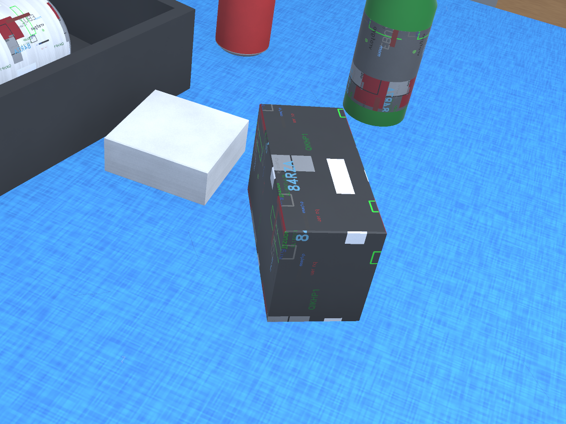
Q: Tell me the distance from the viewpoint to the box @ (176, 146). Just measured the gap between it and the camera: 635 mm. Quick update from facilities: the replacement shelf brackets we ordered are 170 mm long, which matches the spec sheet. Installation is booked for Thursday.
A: 635 mm
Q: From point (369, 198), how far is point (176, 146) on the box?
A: 198 mm
